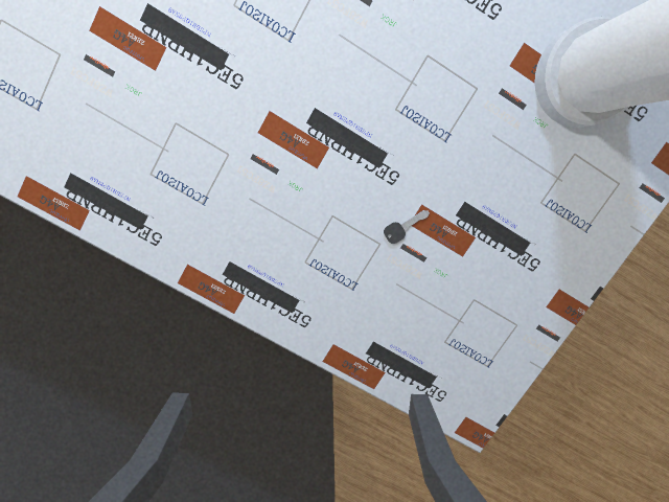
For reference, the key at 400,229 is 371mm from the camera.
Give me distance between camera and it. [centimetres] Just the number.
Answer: 37.1
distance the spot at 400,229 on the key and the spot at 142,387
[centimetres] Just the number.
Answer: 60.5
